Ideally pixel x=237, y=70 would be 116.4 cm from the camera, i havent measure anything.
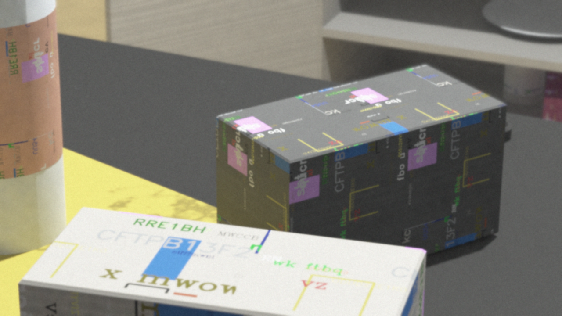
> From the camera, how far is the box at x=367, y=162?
77.6 cm.
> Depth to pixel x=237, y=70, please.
104.4 cm.
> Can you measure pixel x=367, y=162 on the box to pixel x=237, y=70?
28.1 cm.
